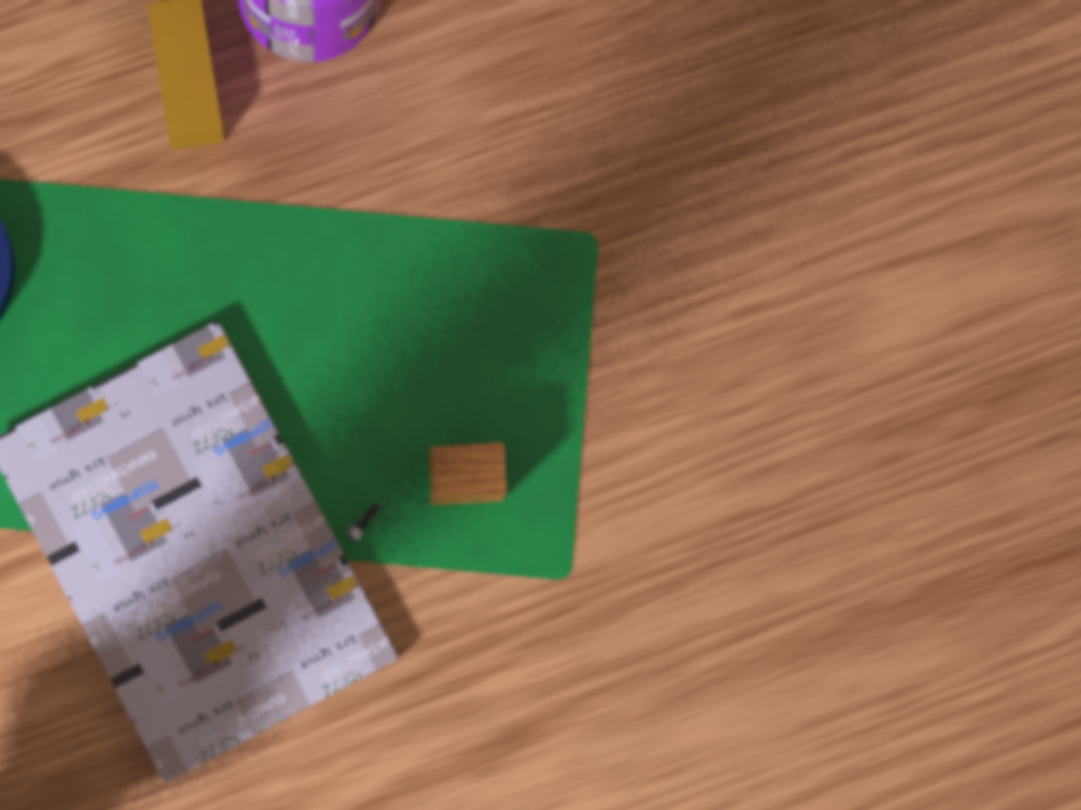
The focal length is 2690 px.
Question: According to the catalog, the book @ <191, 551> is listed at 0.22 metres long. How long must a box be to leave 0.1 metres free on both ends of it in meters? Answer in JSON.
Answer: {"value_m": 0.42}

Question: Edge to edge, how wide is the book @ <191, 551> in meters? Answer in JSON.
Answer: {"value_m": 0.15}

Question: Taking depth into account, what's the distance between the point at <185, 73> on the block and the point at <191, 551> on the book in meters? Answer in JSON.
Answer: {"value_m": 0.28}

